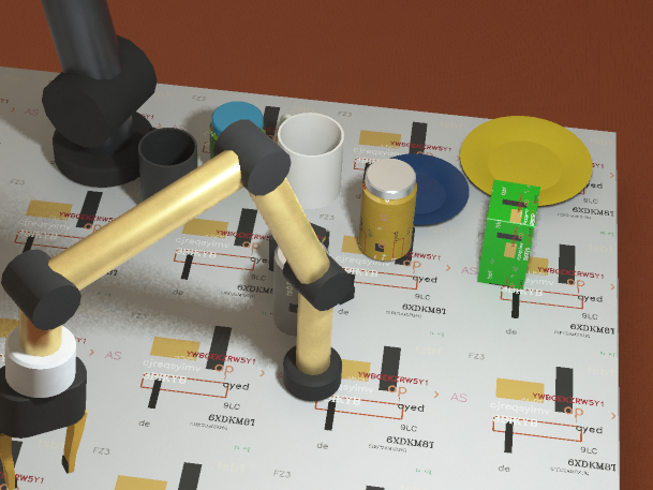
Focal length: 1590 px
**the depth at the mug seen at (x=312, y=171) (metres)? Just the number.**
2.11

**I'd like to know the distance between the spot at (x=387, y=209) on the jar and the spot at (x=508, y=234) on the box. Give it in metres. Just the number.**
0.16

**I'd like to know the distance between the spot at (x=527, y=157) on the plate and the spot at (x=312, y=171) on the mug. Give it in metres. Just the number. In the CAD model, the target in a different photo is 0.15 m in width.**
0.33

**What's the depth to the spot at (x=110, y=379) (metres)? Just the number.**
1.95

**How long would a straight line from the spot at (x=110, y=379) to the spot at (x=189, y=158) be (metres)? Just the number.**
0.32

